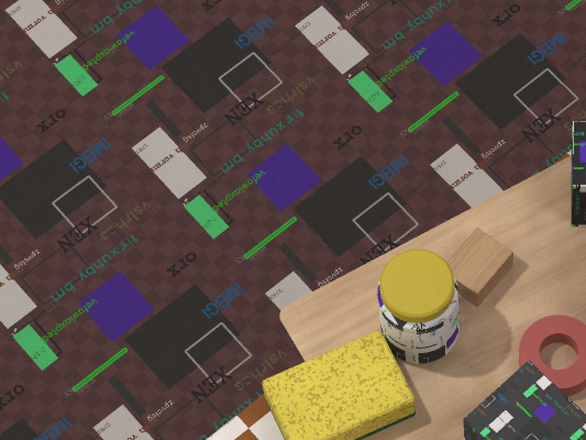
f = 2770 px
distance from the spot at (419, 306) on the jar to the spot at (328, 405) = 0.1 m.
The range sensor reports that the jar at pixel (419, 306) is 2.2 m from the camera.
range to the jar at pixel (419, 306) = 2.2 m.
